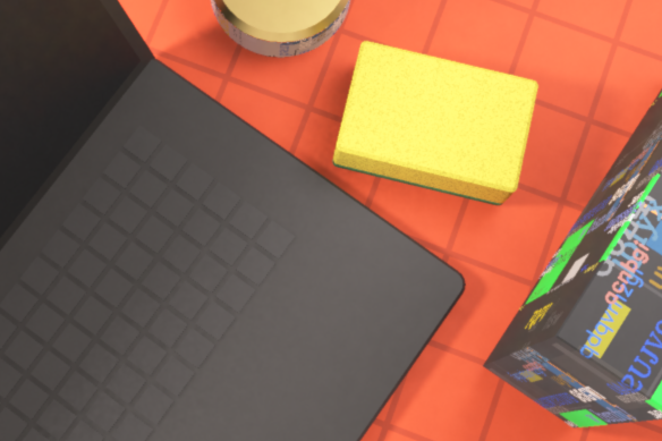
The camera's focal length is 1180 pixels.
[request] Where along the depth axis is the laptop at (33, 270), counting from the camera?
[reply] 65.7 cm
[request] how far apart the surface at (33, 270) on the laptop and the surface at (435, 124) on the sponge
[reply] 24 cm
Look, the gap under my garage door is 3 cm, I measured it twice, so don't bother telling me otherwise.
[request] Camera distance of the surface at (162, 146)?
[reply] 67.7 cm
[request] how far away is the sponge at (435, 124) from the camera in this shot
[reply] 66.1 cm
